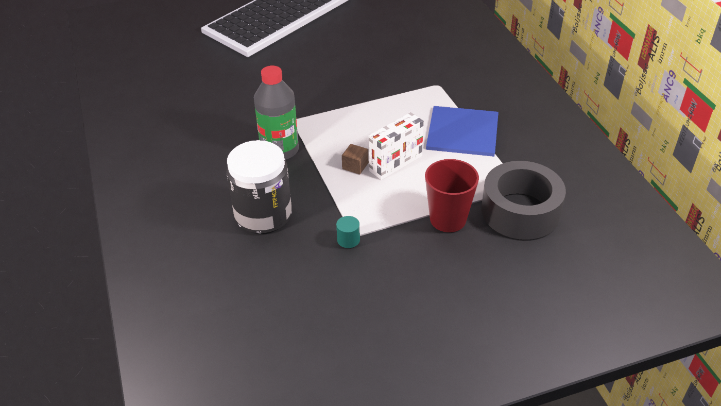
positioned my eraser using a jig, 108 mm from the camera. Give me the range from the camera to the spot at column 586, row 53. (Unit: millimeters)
1595 mm
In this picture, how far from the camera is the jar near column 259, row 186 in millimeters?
1048 mm
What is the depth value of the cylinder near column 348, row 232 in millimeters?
1066 mm
